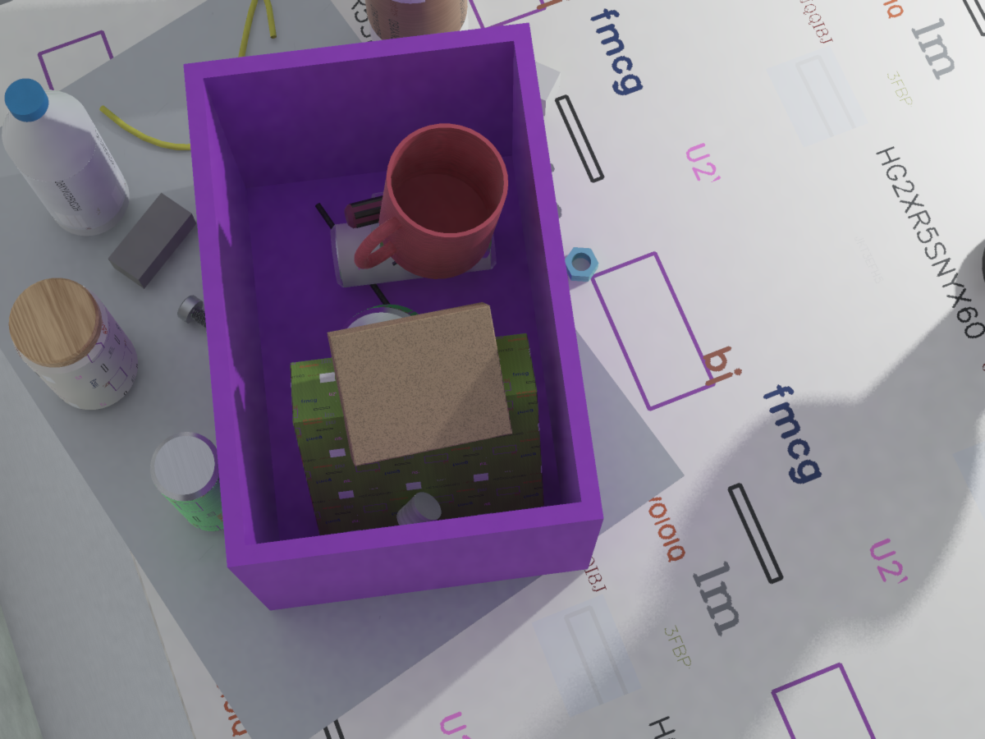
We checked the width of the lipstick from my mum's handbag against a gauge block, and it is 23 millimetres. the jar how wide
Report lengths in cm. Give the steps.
Depth ≈ 129.5 cm
Edges: (39, 376), (107, 310)
Size in the image = sqrt((107 - 39)^2 + (376 - 310)^2) = 95 px
Focal length ≈ 1680 px
Physical size = depth * size in the image / focal length = 129.5 * 95 / 1680 = 7.3 cm
